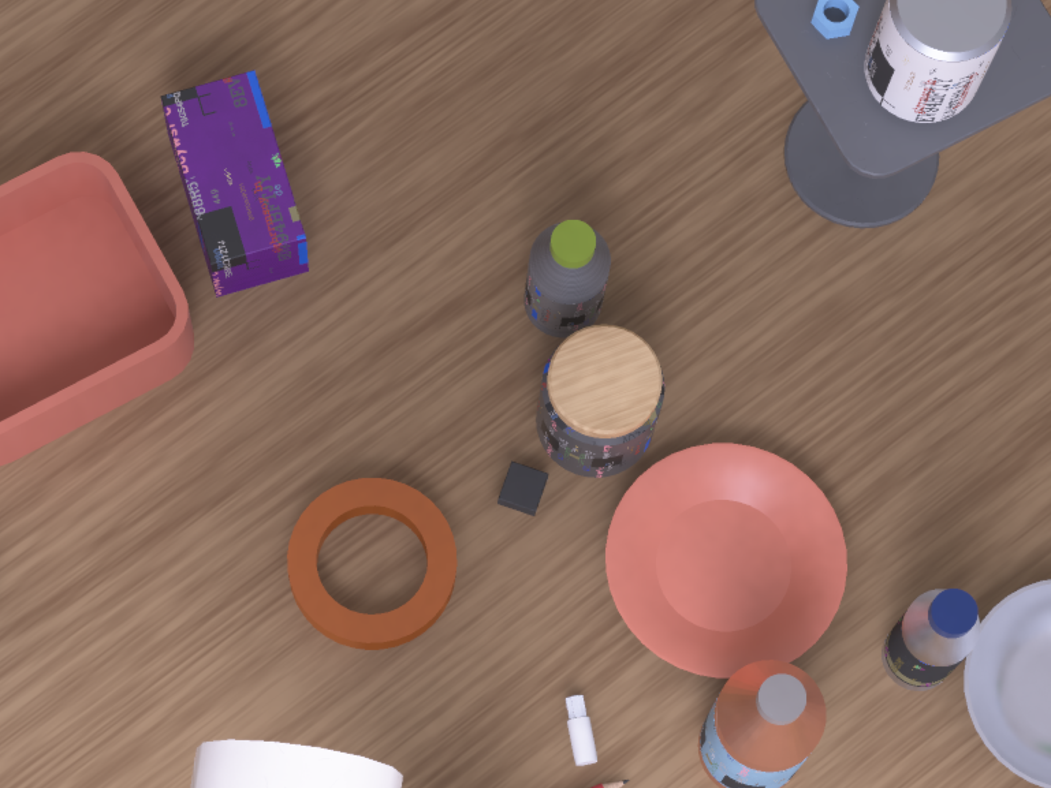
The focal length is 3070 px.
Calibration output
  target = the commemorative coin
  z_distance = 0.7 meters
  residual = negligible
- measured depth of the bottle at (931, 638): 2 meters
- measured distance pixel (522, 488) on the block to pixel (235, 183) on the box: 0.3 meters
